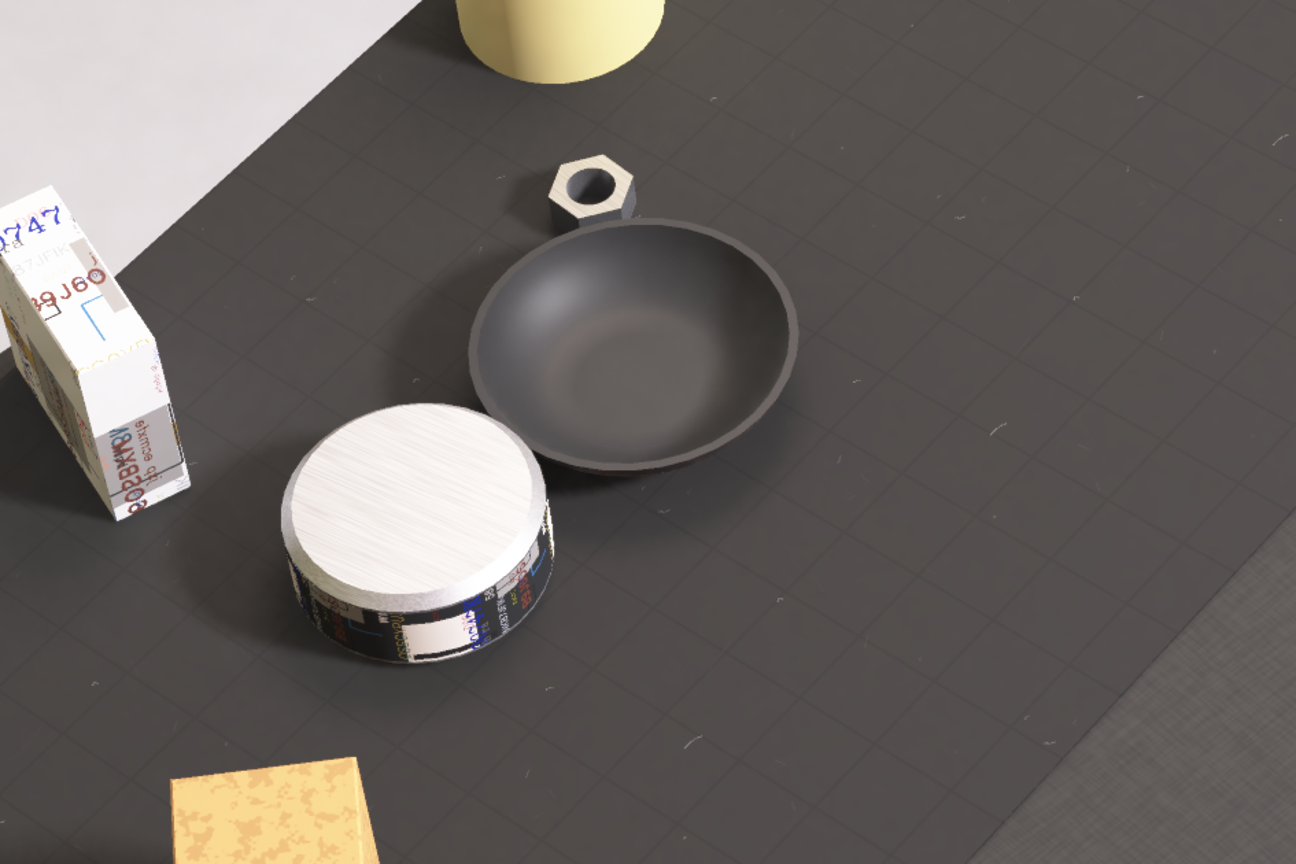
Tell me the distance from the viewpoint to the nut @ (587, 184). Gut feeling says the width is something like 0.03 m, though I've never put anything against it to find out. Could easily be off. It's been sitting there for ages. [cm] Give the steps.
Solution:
True size: about 2.9 cm
Endpoints: (549, 202), (633, 182)
Size in the image = sqrt((633 - 549)^2 + (202 - 182)^2) = 86 px
Focal length: about 5250 px
Distance from the camera = focal length * true size / size in the image = 5250 * 2.9 / 86 = 177.0 cm
